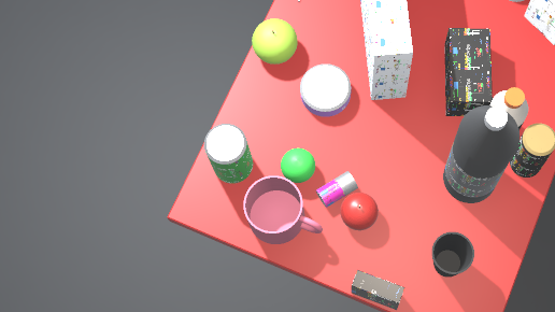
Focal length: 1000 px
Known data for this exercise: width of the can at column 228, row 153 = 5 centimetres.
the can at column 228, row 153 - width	5 centimetres.
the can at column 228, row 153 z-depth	124 centimetres.
